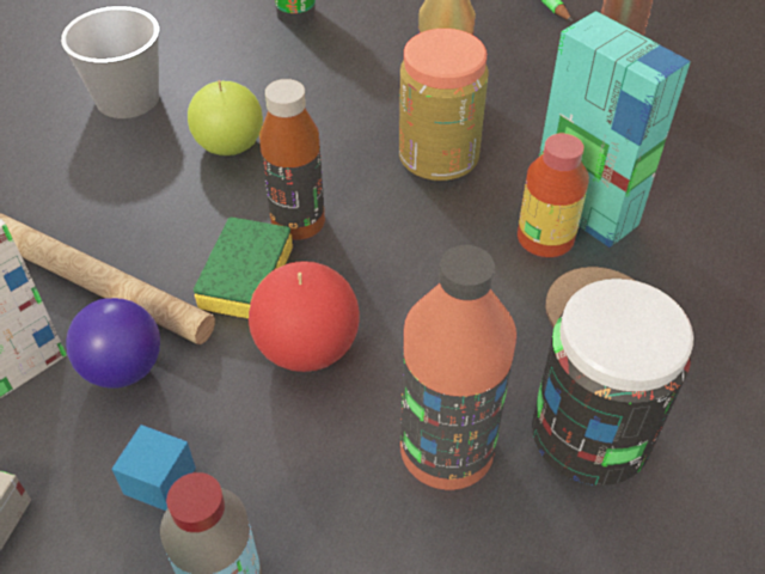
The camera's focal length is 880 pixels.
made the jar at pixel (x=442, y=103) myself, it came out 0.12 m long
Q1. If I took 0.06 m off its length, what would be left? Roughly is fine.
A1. 0.06 m.

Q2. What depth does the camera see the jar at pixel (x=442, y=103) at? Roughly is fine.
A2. 0.68 m.

